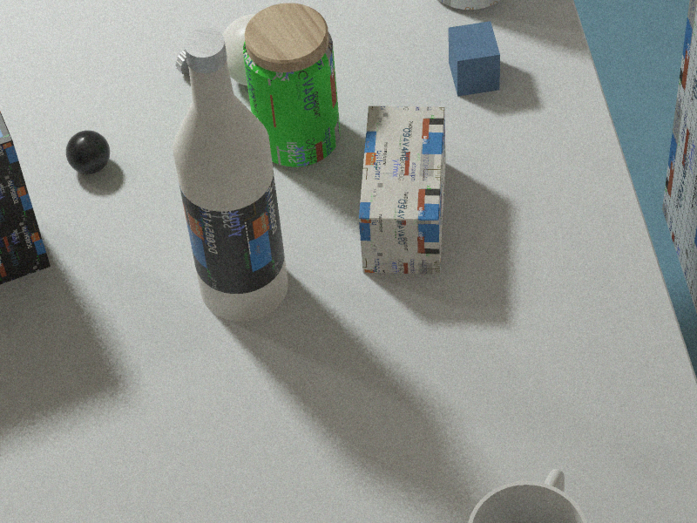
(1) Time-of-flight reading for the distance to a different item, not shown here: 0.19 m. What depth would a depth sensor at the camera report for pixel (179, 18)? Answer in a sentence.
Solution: The depth is 1.8 m.
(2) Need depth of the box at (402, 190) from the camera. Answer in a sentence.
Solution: I'd estimate 1.56 m.
